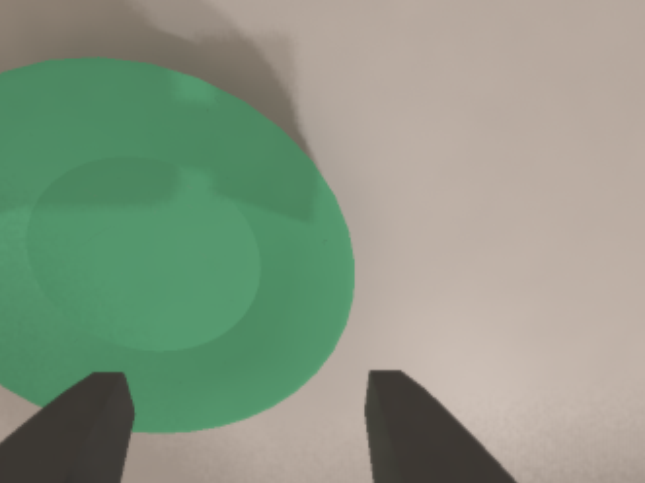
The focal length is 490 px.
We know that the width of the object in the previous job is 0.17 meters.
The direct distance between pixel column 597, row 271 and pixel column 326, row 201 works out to 0.131 meters.
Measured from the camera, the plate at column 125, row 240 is 0.189 meters away.
